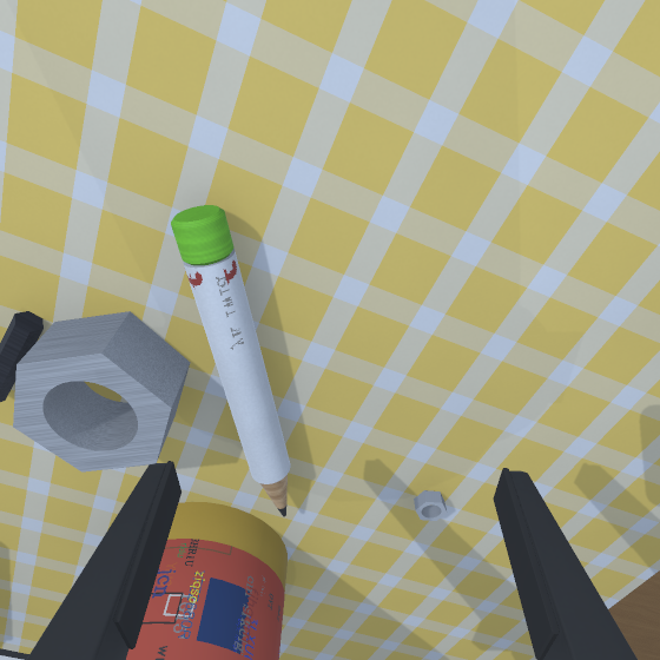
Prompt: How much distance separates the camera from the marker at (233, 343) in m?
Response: 0.132 metres

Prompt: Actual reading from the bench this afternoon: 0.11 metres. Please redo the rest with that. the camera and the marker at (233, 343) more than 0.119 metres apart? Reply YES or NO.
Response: NO

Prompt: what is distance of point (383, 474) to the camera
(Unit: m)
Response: 0.146 metres

